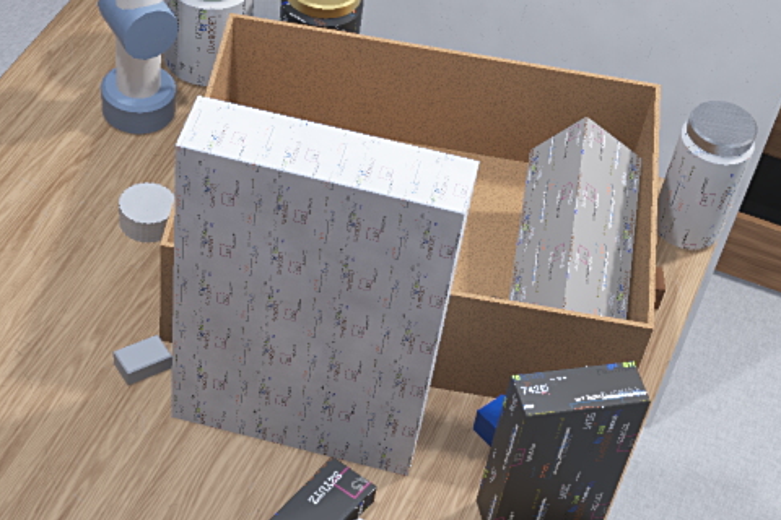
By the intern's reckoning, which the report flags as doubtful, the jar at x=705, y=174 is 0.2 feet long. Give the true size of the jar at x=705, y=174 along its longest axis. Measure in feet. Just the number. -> 0.5
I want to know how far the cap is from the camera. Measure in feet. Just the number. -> 4.7
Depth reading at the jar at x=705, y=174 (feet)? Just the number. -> 4.7
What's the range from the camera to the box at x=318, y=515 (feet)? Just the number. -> 4.1
